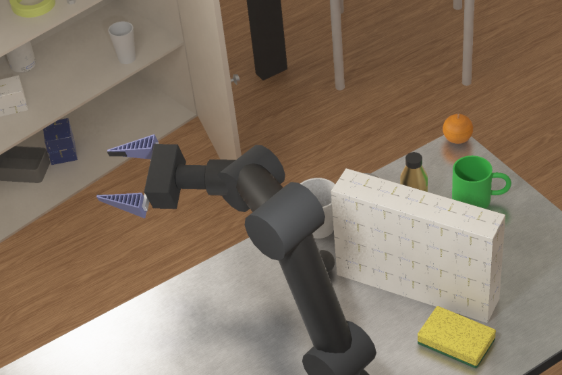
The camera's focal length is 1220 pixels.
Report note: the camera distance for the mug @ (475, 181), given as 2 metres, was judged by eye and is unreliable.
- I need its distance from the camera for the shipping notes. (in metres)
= 2.23
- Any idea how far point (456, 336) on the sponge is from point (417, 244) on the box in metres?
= 0.17
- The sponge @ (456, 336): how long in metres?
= 0.12
